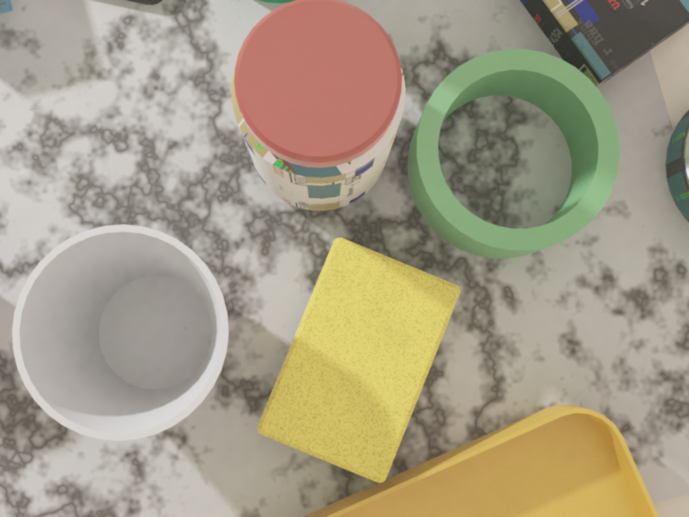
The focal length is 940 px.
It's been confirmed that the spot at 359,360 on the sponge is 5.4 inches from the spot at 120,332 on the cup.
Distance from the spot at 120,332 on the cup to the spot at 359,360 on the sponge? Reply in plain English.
The answer is 5.4 inches.
